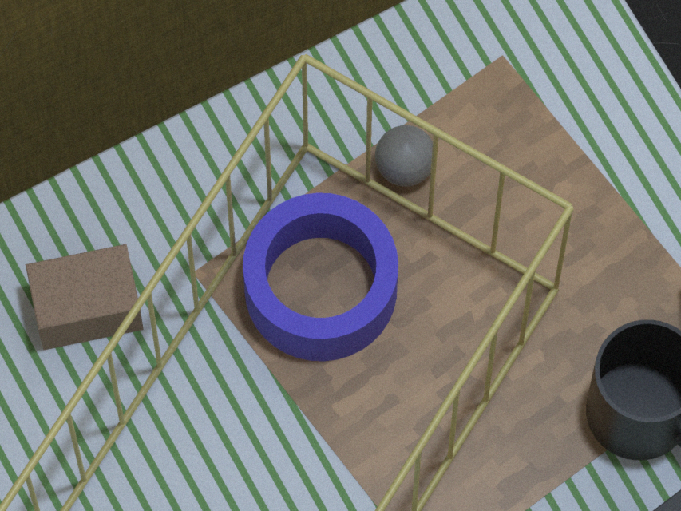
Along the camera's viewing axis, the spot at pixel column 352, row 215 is 2.4 m out.
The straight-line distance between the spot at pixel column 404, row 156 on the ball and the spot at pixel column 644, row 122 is 0.2 m.
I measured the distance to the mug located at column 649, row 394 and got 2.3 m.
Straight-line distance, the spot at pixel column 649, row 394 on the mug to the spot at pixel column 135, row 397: 0.3 m.
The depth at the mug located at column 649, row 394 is 2.3 m.
